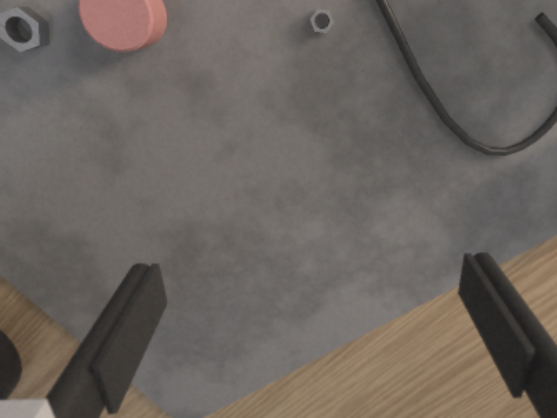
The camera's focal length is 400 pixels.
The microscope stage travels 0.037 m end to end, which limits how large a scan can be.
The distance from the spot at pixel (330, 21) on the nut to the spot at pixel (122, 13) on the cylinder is 0.087 m.
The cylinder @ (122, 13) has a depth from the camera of 0.162 m.
